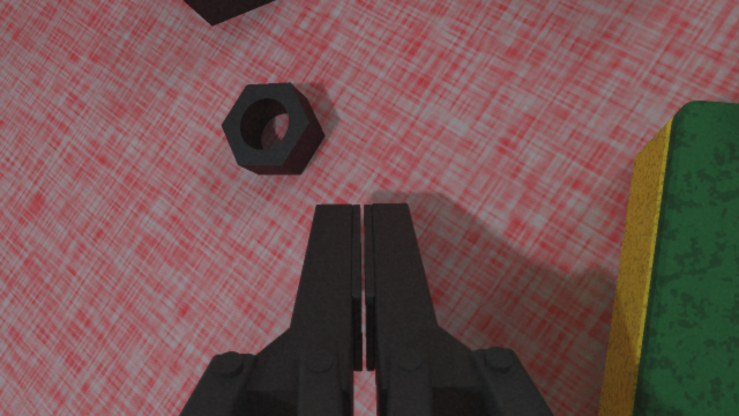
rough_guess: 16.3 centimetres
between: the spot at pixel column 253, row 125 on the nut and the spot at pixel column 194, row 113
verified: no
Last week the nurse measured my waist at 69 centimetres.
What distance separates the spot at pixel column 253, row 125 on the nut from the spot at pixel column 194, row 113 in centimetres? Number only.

2.9

